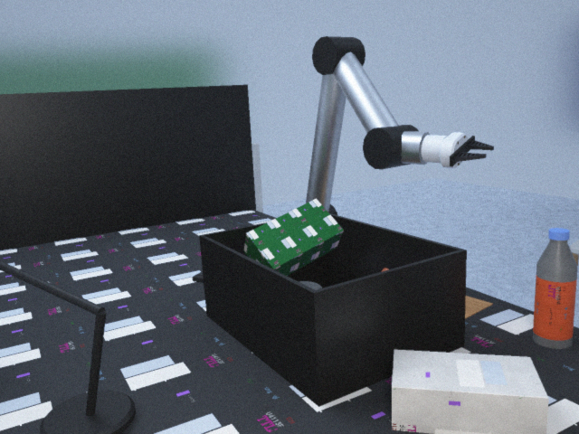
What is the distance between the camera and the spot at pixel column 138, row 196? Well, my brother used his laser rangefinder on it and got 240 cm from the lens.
240 cm
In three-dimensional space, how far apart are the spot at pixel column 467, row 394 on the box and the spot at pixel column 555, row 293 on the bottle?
about 39.8 cm
